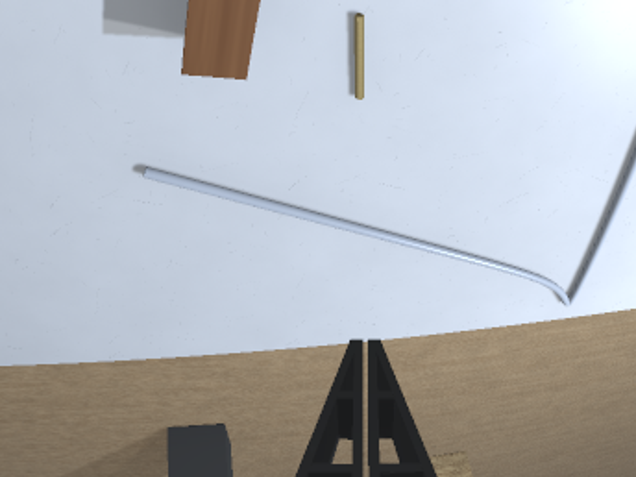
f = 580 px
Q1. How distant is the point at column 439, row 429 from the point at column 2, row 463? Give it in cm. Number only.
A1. 187.1

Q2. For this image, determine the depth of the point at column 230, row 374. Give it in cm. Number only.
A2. 170.5

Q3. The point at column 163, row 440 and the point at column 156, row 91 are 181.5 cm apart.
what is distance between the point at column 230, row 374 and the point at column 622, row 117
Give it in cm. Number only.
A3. 139.7

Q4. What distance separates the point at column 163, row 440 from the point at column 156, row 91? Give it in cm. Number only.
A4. 181.5

